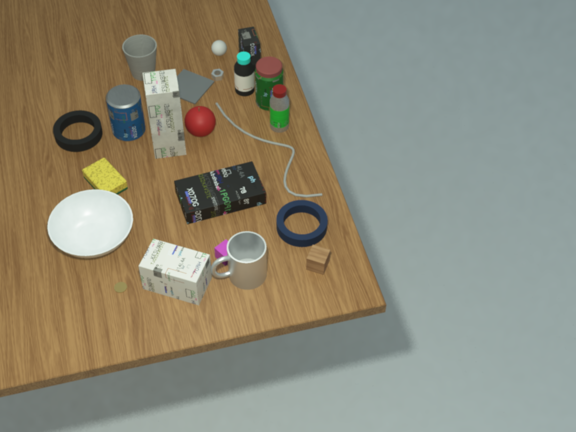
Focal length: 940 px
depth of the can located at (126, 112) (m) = 2.01
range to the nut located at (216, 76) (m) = 2.2
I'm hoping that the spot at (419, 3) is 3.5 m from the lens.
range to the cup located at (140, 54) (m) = 2.22
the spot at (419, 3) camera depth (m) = 3.67
